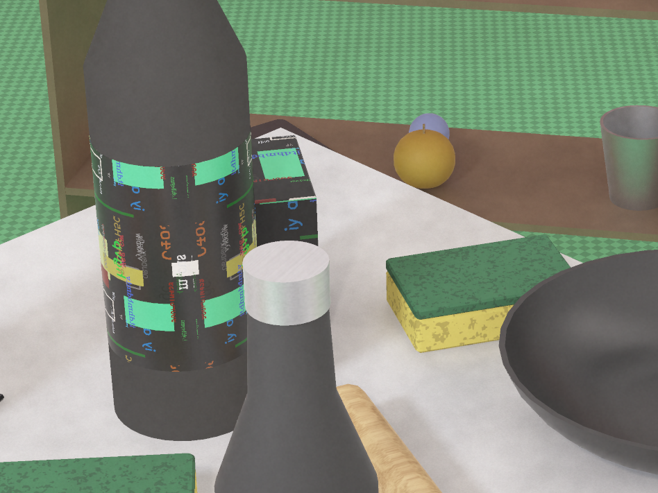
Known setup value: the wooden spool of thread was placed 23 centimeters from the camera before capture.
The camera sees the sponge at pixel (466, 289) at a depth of 116.8 centimeters.
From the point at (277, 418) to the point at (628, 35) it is 251.2 centimeters.
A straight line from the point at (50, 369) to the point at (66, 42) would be 117 centimeters long.
